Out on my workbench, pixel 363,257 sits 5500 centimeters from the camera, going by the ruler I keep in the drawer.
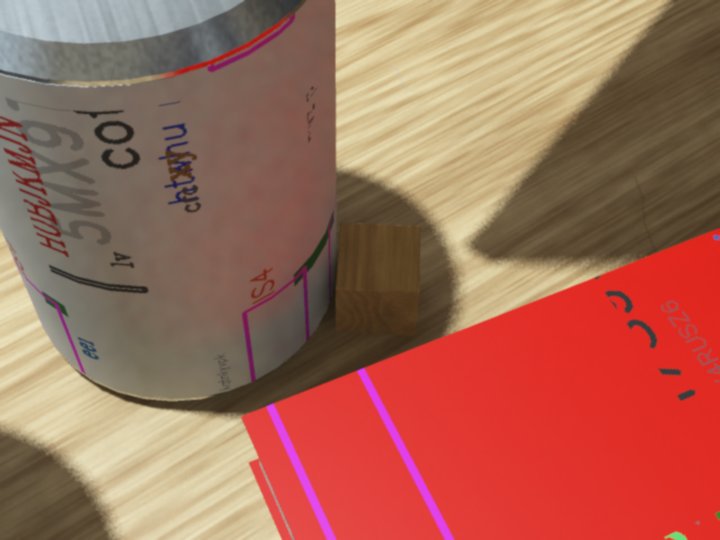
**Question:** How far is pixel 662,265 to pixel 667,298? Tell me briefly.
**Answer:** The distance is about 1 centimeter.

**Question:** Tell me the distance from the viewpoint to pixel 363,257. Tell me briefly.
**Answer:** It looks closer to 25 centimeters, so I'd double-check that 5500 centimeters.

